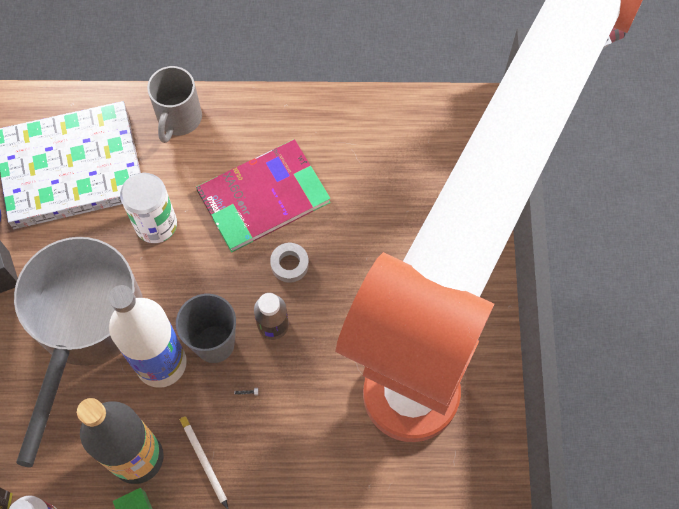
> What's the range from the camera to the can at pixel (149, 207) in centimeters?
149.5 centimetres.
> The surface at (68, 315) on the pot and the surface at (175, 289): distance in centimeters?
16.3 centimetres.
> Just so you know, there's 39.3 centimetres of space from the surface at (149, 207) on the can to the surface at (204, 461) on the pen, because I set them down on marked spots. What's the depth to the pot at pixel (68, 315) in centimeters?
164.3 centimetres.
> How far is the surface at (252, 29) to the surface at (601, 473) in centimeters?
151 centimetres.
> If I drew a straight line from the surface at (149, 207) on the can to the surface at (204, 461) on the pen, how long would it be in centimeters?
39.3 centimetres.
